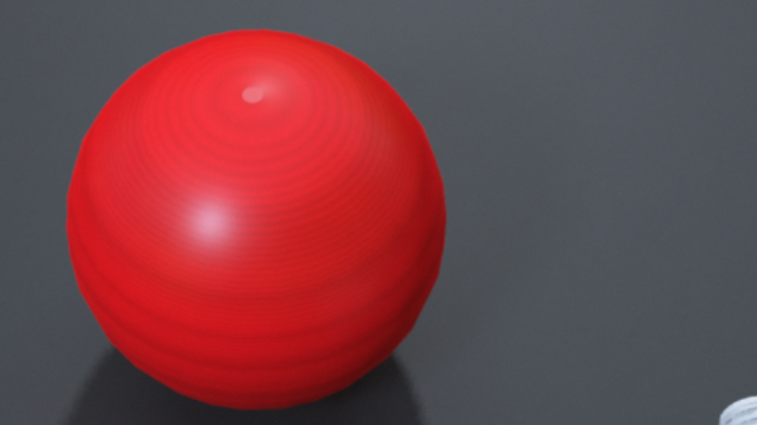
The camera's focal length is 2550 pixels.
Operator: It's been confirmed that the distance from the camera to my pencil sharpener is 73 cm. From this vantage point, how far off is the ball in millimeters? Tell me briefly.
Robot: 249 mm from the camera.
